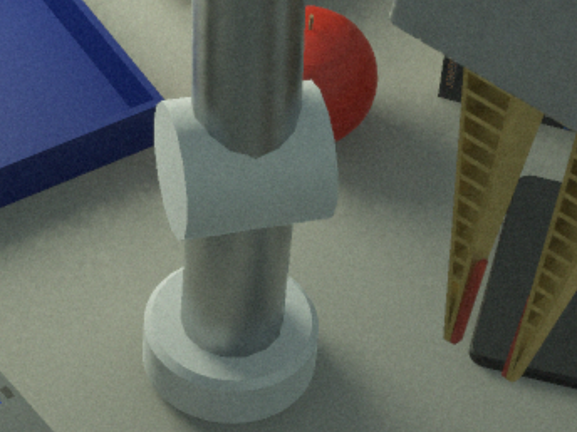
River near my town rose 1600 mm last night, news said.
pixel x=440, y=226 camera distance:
1700 mm.
